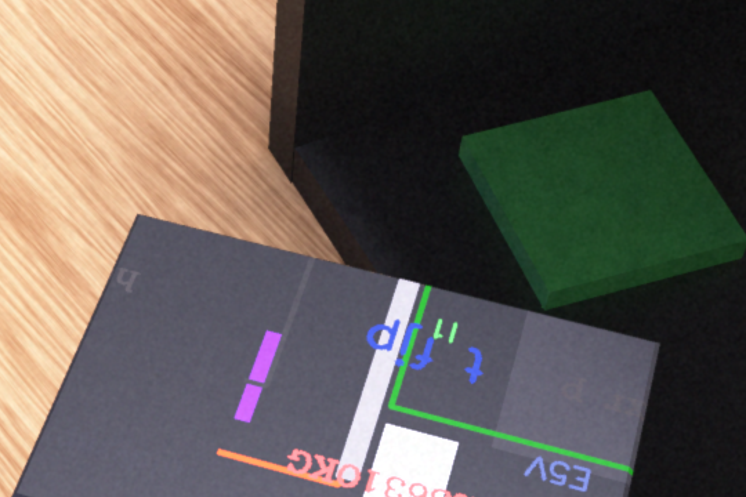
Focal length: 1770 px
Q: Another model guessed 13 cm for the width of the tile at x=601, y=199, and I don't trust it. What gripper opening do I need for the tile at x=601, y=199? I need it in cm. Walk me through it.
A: Depth ≈ 51.3 cm
Endpoints: (497, 224), (702, 170)
Apparent size = sqrt((702 - 497)^2 + (224 - 170)^2) = 212 px
True size = depth * apparent size / focal length = 51.3 * 212 / 1770 = 6.1 cm
